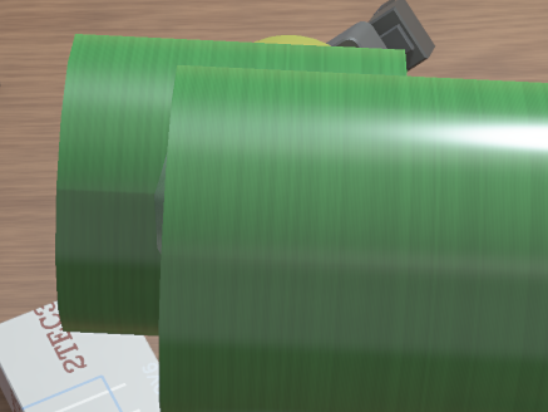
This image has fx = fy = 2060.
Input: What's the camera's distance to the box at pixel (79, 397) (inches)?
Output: 40.3
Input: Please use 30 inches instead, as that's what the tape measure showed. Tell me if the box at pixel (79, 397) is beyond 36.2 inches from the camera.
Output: no
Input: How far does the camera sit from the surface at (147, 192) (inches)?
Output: 18.1
